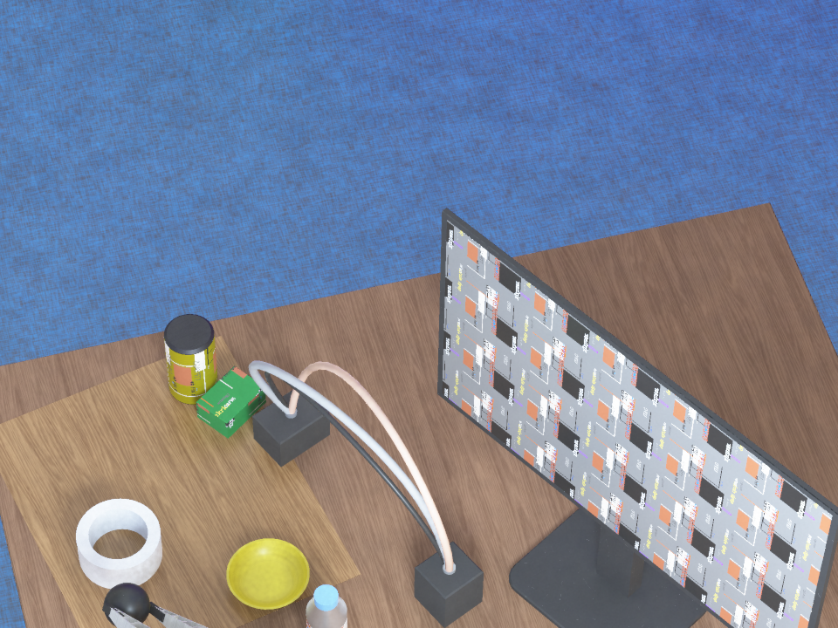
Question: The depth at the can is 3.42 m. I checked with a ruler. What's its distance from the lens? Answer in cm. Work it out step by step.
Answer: Distance from the camera = 342.0 cm, as given
There's nothing to calculate: the depth is 342.0 cm.
